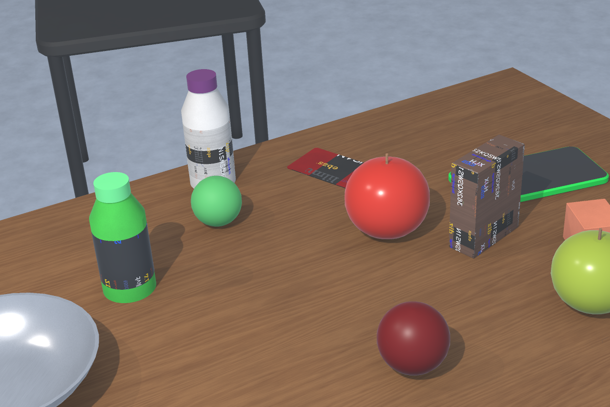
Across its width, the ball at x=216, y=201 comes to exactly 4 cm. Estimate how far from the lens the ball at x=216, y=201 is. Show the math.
Actual span = 4.0 cm (from the question)
Edge pixels: (198, 183), (234, 218)
Span in the image = √((234 - 198)² + (218 - 183)²) = 50 px
Focal length ≈ 990 px
Depth = focal length · actual span / span in the image = 990 · 4.0 / 50 = 79.2 cm
